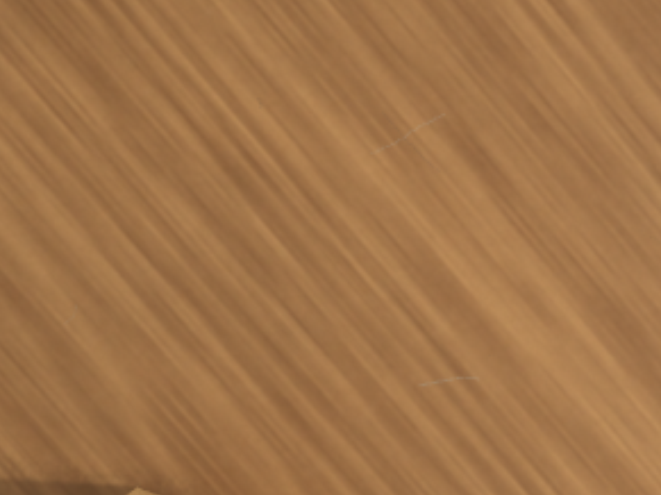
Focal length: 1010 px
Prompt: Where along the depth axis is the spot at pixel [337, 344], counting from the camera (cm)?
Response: About 21.5 cm

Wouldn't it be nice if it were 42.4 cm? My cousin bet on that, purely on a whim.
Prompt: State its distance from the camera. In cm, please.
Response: About 21.5 cm

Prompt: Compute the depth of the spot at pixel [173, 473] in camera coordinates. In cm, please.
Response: About 21.9 cm

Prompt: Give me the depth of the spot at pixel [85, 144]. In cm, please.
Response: About 22 cm

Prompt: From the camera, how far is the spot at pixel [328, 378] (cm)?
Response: About 21.5 cm

